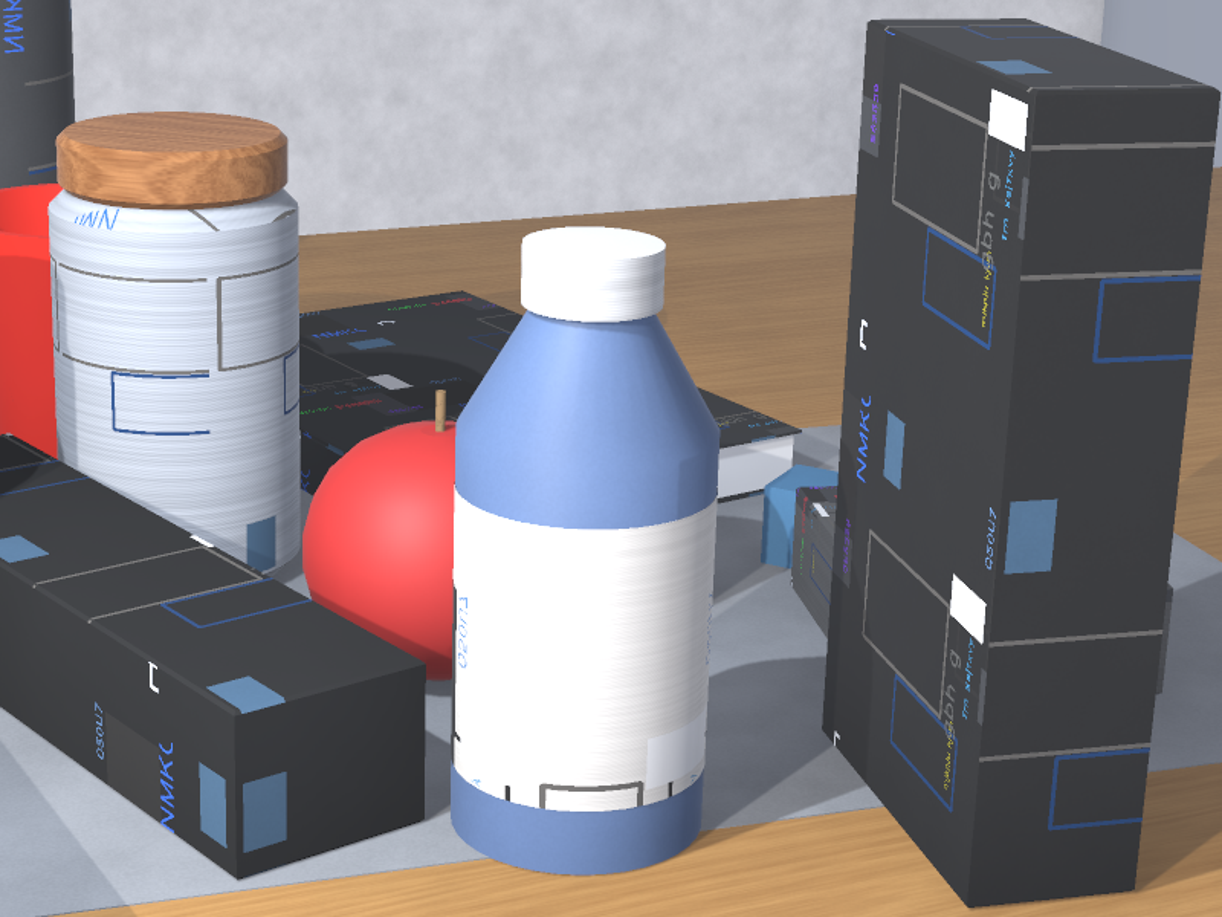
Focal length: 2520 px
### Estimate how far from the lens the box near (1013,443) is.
49.9 cm

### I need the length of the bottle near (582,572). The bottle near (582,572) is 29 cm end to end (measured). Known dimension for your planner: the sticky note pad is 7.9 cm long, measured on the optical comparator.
29 cm

